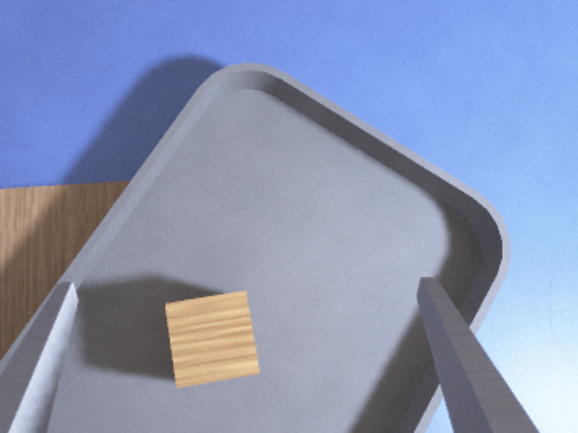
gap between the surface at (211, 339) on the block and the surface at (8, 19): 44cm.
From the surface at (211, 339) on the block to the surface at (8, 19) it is 44cm.
